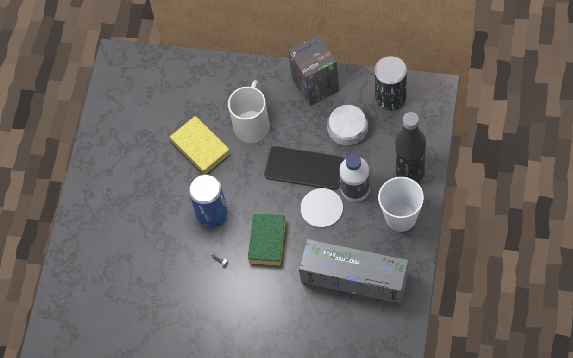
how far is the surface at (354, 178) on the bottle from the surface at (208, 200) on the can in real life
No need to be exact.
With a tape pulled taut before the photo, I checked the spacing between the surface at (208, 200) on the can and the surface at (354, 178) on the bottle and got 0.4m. Straight line: 0.4m.
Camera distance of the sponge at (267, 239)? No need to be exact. The depth is 3.8m.
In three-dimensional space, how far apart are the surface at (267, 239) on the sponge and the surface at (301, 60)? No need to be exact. Straight line: 0.5m.
